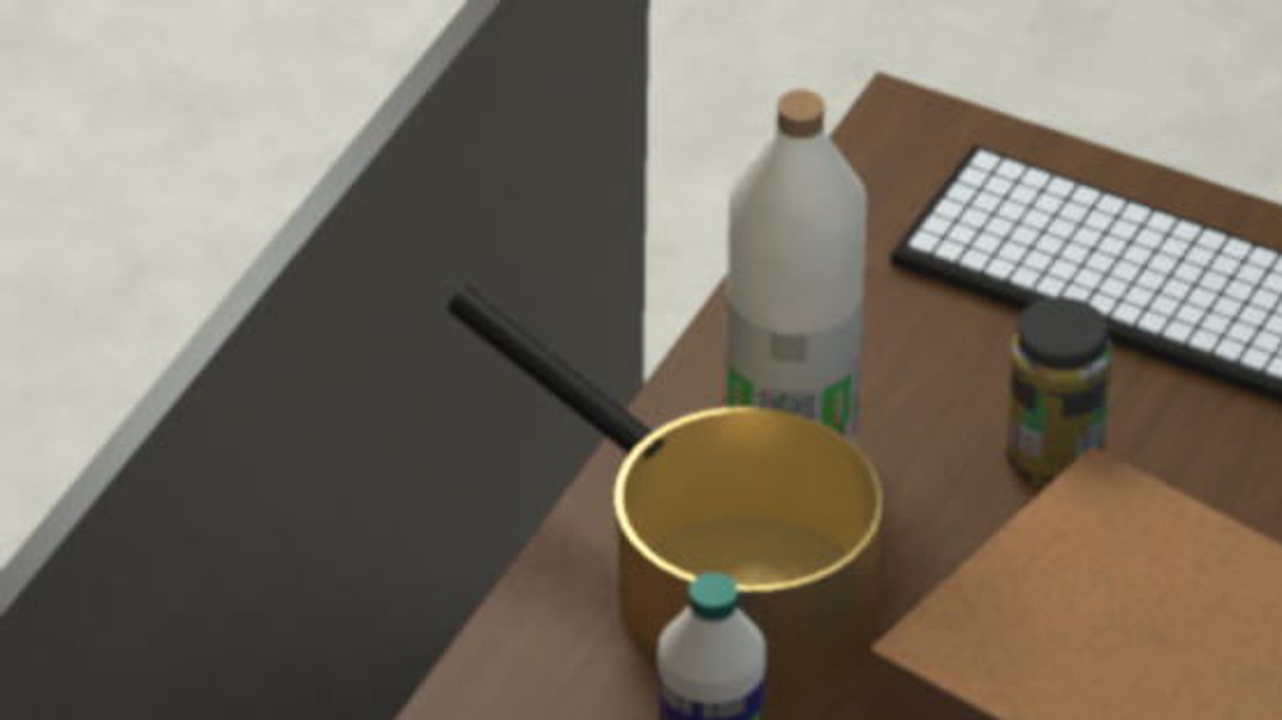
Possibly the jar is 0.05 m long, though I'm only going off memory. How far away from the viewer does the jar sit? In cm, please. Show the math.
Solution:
Actual size ≈ 12.4 cm
Edge pixels: (1053, 481), (1064, 298)
Size in the image = √((1064 - 1053)² + (481 - 298)²) = 183 px
Focal length ≈ 7580 px
Distance = focal length · actual size / size in the image = 7580 · 12.4 / 183 = 513.6 cm
